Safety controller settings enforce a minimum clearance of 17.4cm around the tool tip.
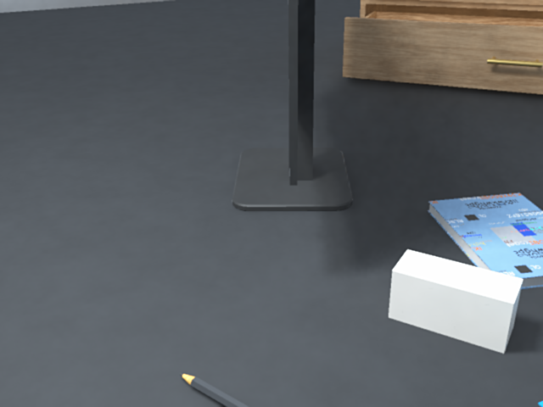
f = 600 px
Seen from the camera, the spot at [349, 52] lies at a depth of 138.3cm.
